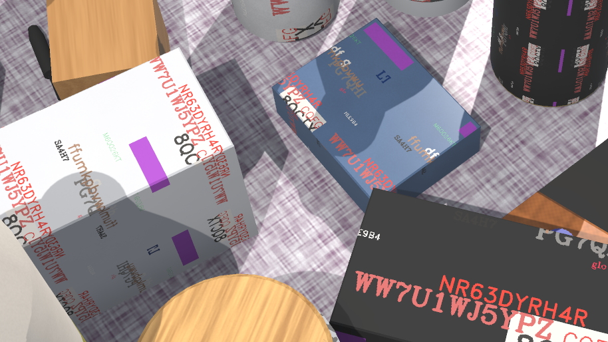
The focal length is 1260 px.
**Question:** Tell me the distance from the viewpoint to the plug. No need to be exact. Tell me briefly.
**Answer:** The camera is 70 cm from the plug.

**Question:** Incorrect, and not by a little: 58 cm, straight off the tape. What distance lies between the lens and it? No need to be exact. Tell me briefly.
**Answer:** That's 58 cm.

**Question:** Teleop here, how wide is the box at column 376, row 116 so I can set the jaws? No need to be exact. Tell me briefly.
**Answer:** 8 cm wide.

